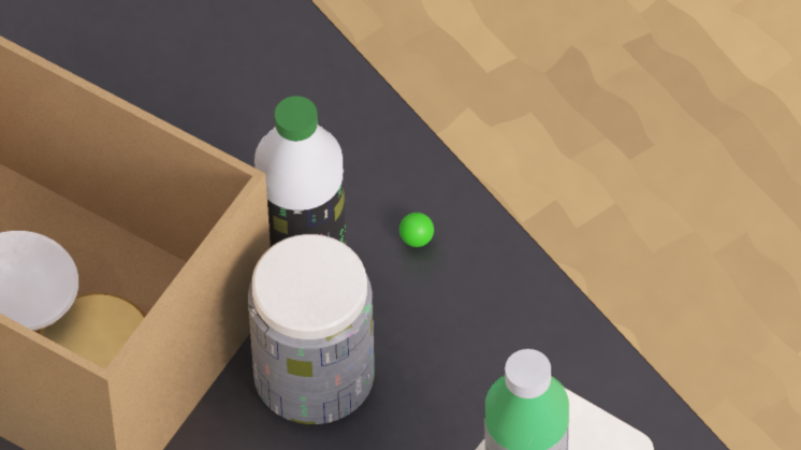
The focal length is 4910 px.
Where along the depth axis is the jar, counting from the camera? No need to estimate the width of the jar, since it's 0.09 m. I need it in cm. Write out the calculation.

Real size ≈ 9.0 cm, as given
Edges: (250, 331), (371, 327)
Apparent size = √((371 − 250)² + (331 − 327)²) = 121 px
Distance = focal length × real size ÷ apparent size = 4910 × 9.0 ÷ 121 = 365.2 cm
